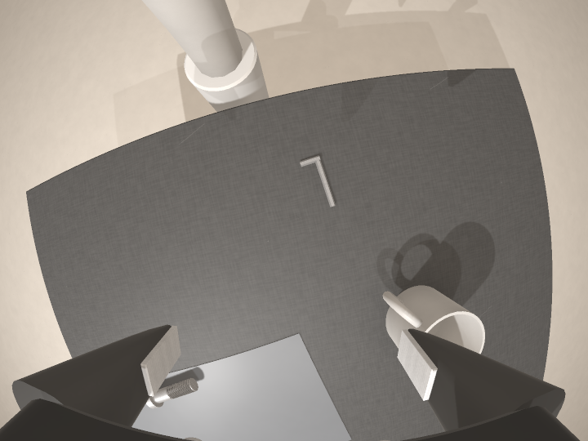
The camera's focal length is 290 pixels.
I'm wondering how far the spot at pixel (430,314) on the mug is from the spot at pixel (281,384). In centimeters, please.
A straight line from the spot at pixel (430,314) on the mug to the spot at pixel (281,384) would be 21.3 cm long.
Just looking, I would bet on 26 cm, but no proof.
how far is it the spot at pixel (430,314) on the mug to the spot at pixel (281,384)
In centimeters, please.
A straight line from the spot at pixel (430,314) on the mug to the spot at pixel (281,384) would be 21.3 cm long.
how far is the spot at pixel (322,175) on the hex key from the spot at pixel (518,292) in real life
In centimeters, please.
Taking depth into account, the spot at pixel (322,175) on the hex key and the spot at pixel (518,292) are 34.1 cm apart.
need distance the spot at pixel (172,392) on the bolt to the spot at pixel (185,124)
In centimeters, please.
In the real scene, the spot at pixel (172,392) on the bolt and the spot at pixel (185,124) are separated by 34.7 cm, point to point.
